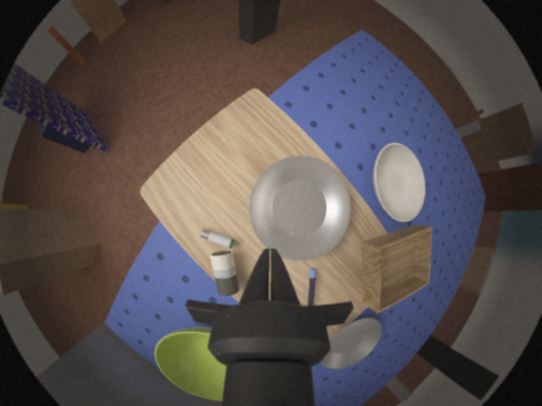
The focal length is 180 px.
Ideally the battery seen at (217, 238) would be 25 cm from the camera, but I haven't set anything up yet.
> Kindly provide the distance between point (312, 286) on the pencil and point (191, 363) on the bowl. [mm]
286
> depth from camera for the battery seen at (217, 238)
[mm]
249
